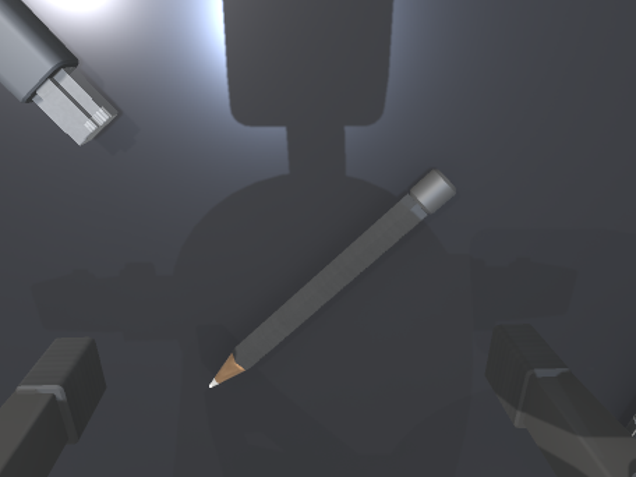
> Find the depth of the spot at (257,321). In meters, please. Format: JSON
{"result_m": 0.15}
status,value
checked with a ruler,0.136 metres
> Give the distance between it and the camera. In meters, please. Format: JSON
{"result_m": 0.136}
